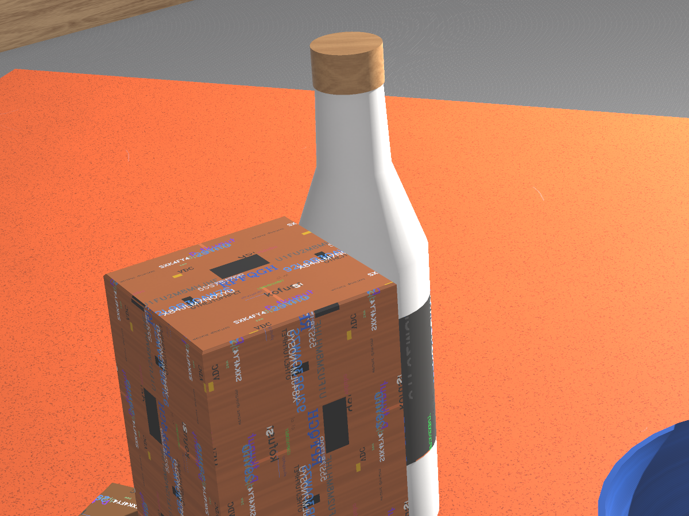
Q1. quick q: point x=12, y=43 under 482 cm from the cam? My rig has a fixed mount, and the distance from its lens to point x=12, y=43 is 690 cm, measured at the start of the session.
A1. no

